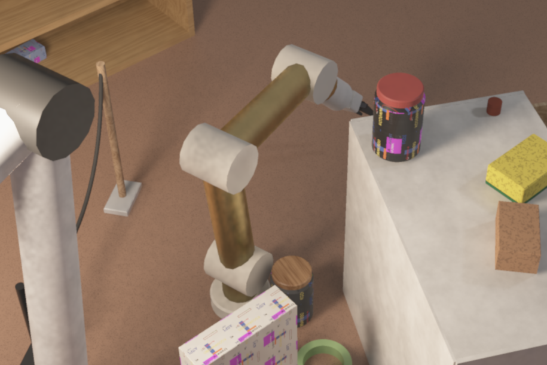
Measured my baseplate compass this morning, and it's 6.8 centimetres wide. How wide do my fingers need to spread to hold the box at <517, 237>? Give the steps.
Depth ≈ 147.0 cm
Endpoints: (495, 237), (540, 237)
Apparent span = 540 - 495 = 45 px
Focal length ≈ 1020 px
True span = depth · apparent span / focal length = 147.0 · 45 / 1020 = 6.5 cm
